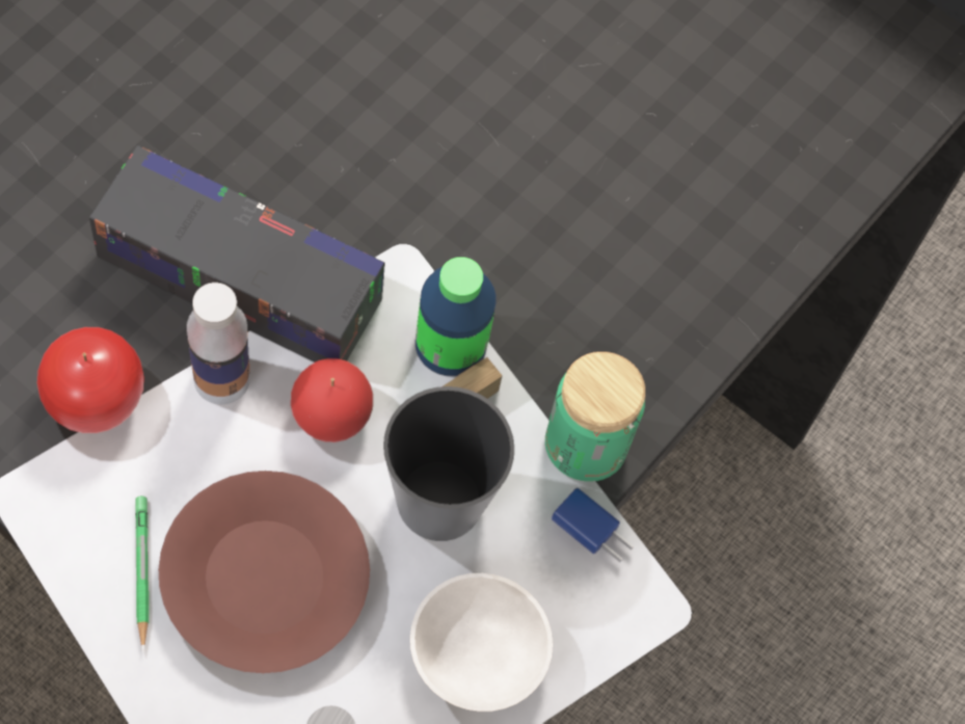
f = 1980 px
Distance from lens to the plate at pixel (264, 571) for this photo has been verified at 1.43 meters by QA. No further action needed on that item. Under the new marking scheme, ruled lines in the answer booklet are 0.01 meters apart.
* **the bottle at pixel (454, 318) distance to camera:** 1.42 meters
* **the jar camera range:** 1.37 meters
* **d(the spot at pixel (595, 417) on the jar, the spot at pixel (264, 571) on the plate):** 0.26 meters
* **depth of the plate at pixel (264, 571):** 1.43 meters
